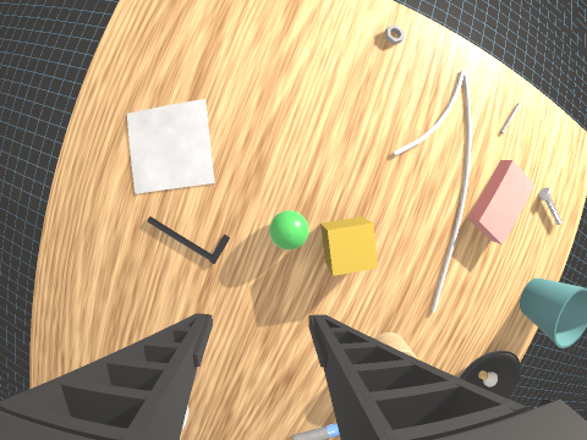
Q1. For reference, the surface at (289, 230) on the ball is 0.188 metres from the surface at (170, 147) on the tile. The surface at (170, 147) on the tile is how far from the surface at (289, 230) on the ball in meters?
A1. 0.188 metres

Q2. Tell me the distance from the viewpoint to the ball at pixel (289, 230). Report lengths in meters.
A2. 0.383 metres

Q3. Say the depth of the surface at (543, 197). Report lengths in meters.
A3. 0.436 metres

